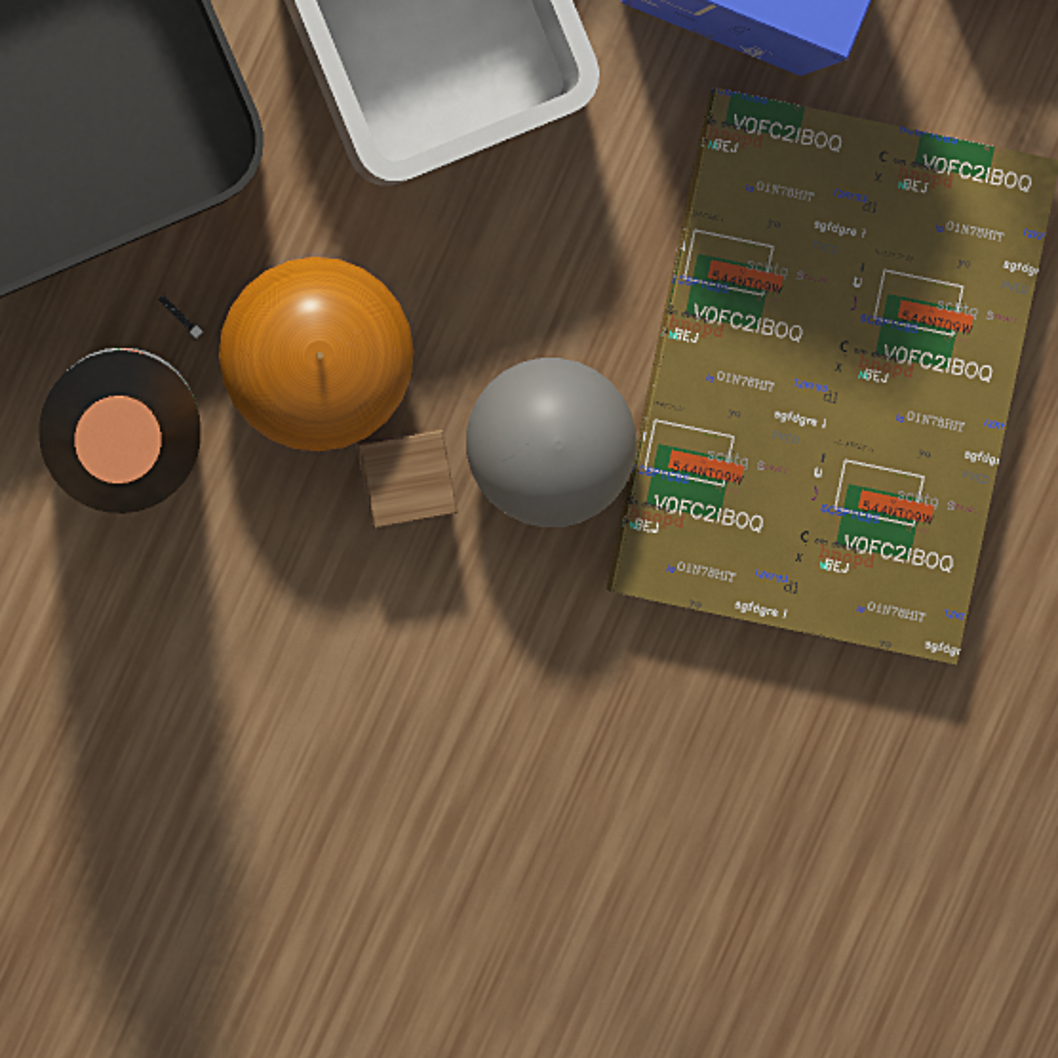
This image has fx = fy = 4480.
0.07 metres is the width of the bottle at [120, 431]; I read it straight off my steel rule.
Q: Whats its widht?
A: 0.07 metres.
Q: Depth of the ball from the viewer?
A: ~2.07 metres.
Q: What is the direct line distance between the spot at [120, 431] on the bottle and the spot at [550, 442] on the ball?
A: ~0.28 metres.
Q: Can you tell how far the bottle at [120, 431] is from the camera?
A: ~1.87 metres.
